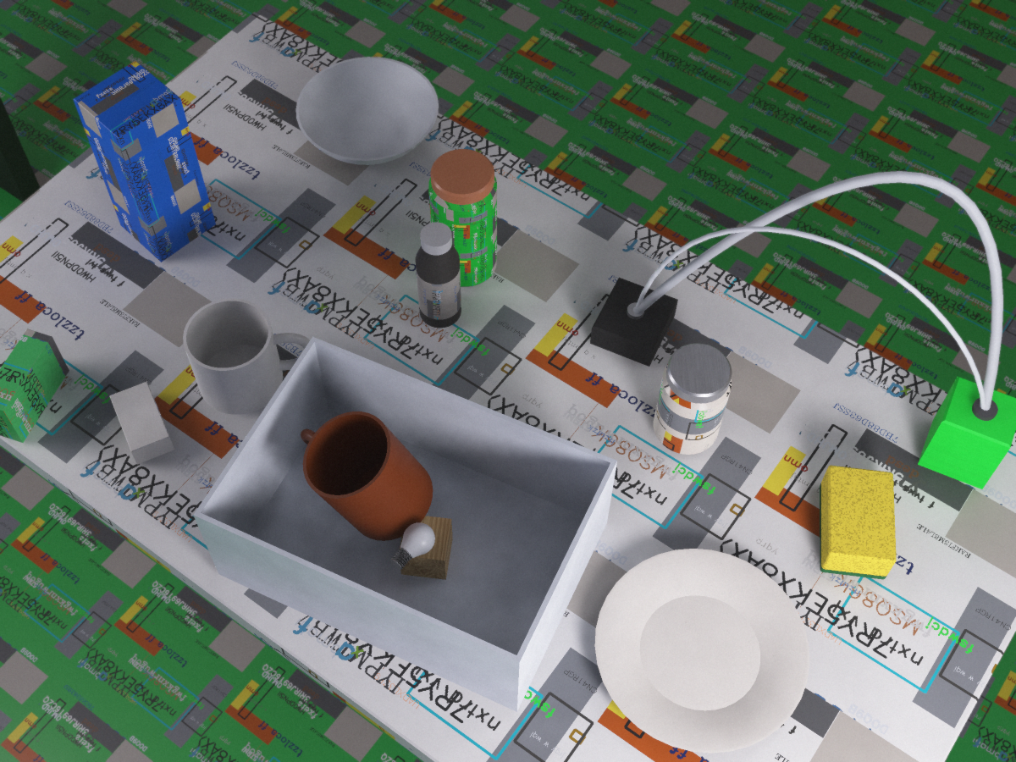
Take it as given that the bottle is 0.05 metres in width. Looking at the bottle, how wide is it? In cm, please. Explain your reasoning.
Actual size ~ 5.0 cm, as given
Answer: 5.0 cm
